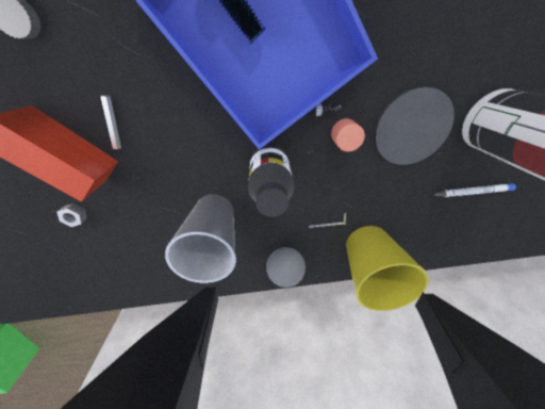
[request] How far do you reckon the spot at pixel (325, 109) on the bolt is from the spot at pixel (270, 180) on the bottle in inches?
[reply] 4.2 inches
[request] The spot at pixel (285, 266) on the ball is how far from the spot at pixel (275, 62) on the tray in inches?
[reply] 9.6 inches
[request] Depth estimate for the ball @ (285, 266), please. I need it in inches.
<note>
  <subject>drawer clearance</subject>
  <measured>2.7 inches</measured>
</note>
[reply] 13.3 inches
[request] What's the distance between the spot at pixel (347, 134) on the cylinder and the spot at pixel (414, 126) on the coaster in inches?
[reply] 3.4 inches
